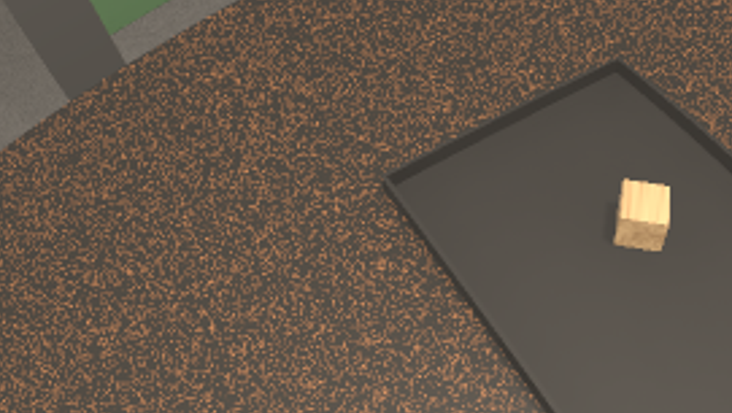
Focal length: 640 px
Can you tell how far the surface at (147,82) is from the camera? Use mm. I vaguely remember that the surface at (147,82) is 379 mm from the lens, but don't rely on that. ~494 mm
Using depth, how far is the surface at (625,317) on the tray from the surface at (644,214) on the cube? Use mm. ~52 mm
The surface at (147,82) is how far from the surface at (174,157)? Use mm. ~104 mm
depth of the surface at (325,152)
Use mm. ~402 mm
